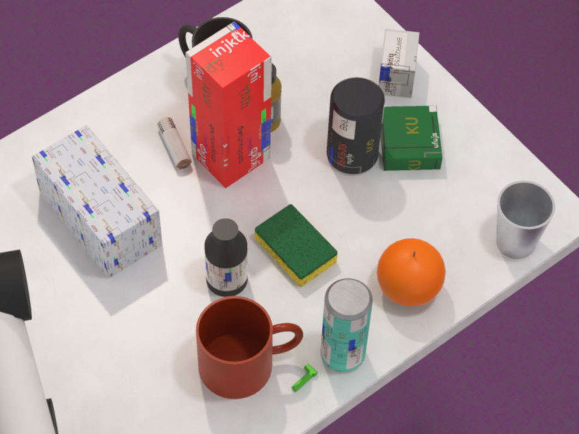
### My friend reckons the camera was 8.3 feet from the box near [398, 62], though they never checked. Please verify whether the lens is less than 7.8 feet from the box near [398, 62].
Yes

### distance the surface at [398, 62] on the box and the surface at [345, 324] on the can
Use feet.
1.4 feet

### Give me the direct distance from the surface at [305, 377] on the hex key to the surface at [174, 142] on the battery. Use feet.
1.2 feet

